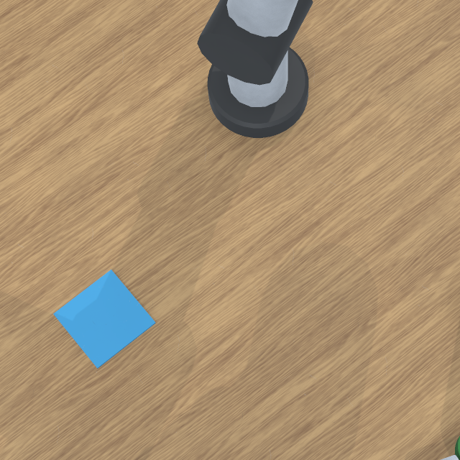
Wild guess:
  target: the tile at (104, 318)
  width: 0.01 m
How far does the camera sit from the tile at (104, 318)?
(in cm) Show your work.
True size ≈ 8.0 cm
Edges: (75, 341), (132, 296)
Size in the image = √((132 - 75)² + (341 - 296)²) = 73 px
Focal length ≈ 1320 px
Distance = focal length × true size / size in the image = 1320 × 8.0 / 73 = 144.7 cm
